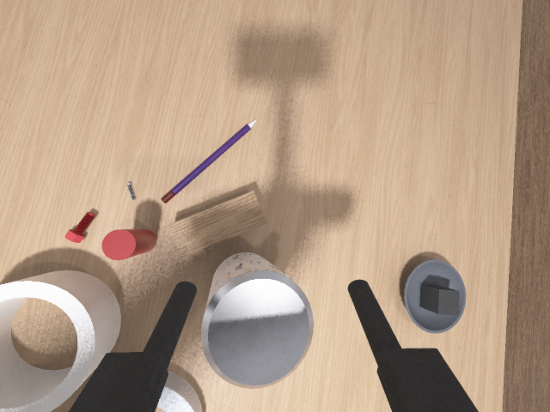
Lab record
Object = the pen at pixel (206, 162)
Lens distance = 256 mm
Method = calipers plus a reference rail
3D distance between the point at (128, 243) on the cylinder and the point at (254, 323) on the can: 117 mm
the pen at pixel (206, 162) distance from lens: 256 mm
